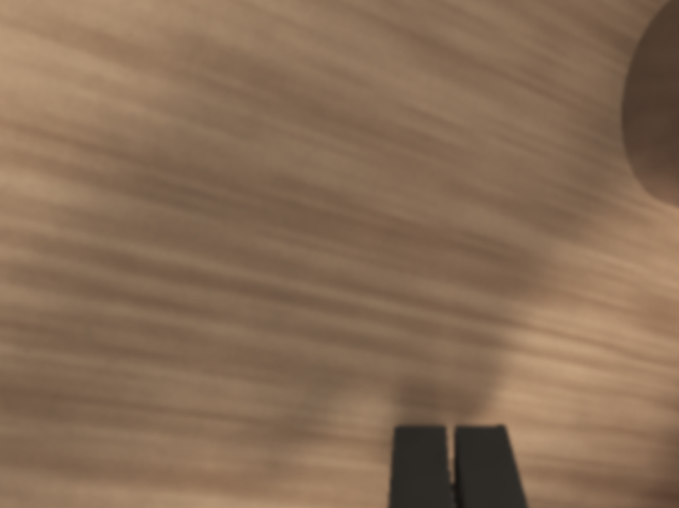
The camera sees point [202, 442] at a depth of 12.5 centimeters.
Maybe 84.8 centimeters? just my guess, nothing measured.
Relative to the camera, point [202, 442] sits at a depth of 12.5 centimeters.
